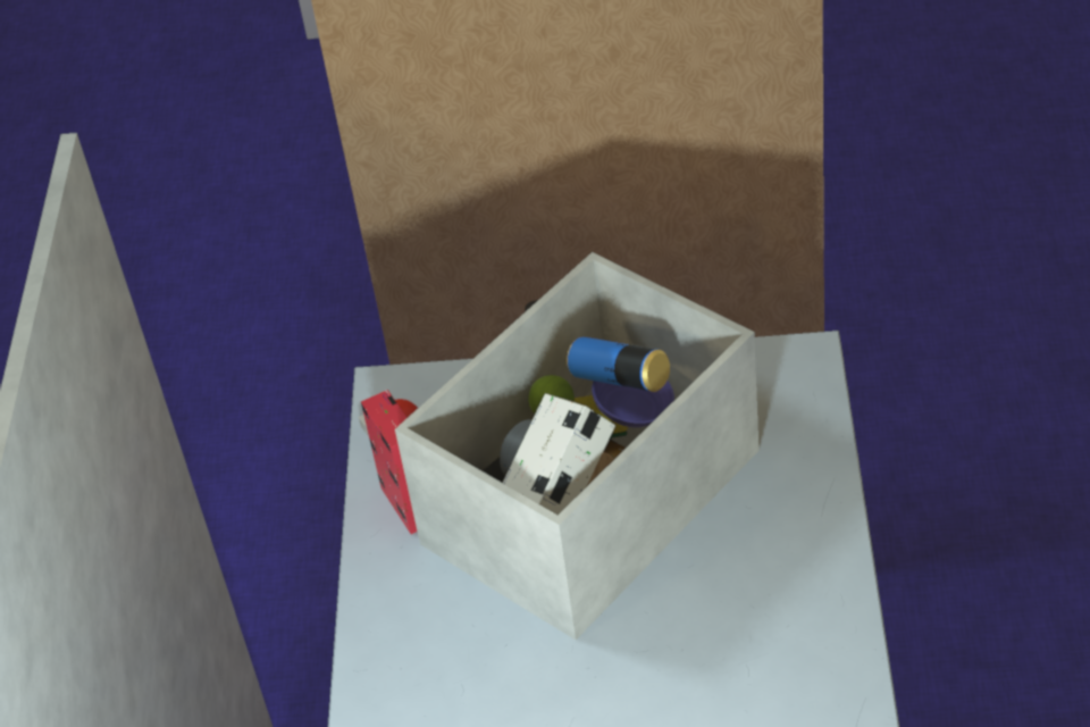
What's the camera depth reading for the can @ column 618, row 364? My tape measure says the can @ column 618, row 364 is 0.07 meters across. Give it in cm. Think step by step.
Actual span ≈ 7.0 cm, as given
Edges: (614, 384), (622, 343)
Apparent span = √((622 − 614)² + (384 − 343)²) = 42 px
Focal length ≈ 2110 px
Depth = focal length × actual span ÷ apparent span = 2110 × 7.0 ÷ 42 = 351.7 cm
